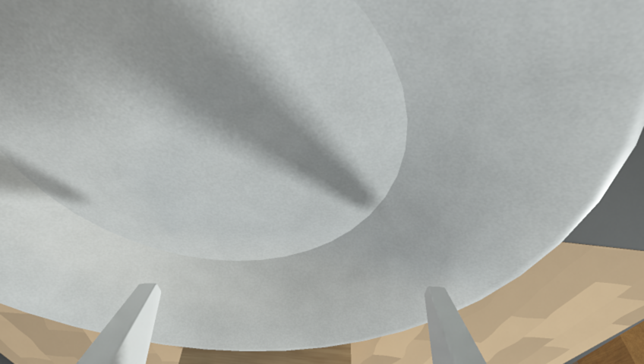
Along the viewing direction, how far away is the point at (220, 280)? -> 14.3 centimeters
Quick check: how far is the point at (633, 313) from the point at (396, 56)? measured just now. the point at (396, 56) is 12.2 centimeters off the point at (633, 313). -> 12.2 centimeters
